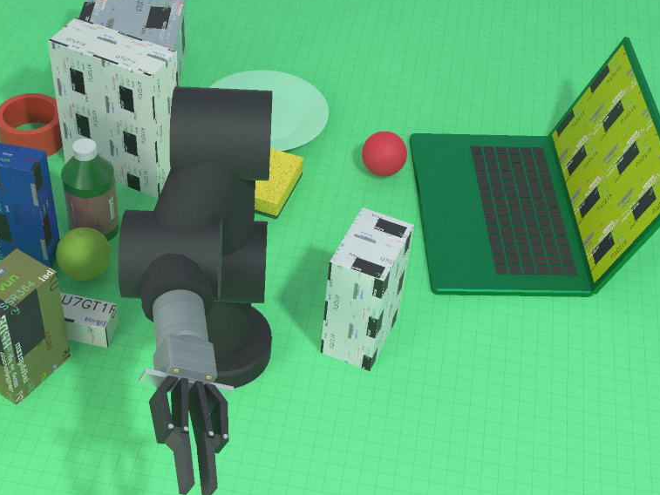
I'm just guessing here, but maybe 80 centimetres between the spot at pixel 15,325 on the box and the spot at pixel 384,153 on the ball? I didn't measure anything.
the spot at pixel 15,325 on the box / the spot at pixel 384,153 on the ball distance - 60.2 centimetres
